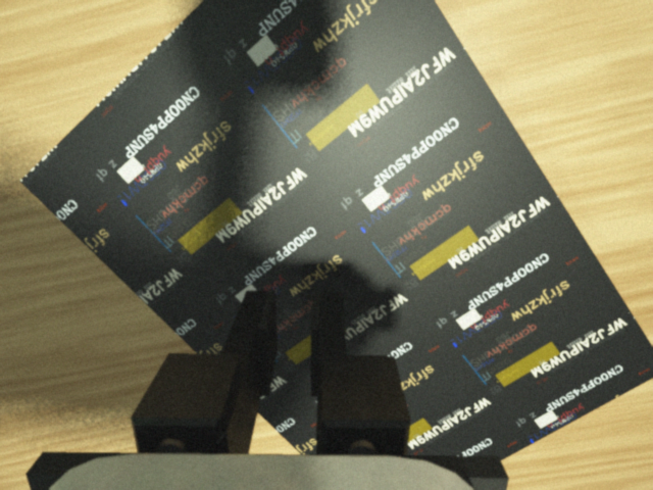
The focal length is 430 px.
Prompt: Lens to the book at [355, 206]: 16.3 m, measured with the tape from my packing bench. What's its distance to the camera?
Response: I think there's been a mix-up: it looks like 16.3 centimetres, not 16.3 m.

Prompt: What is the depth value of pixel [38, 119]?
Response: Close to 18.6 centimetres.

